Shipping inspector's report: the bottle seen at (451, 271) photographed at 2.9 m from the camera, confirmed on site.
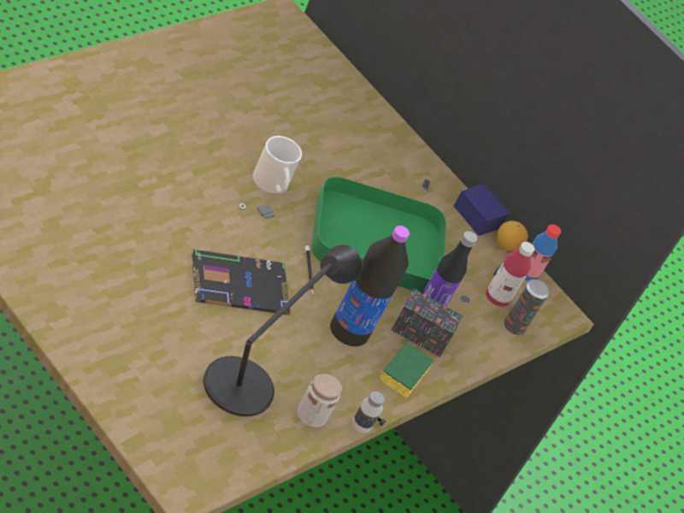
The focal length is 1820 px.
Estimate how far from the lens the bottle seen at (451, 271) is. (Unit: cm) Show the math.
Distance ≈ 290.0 cm (given)
So the depth is 290.0 cm.
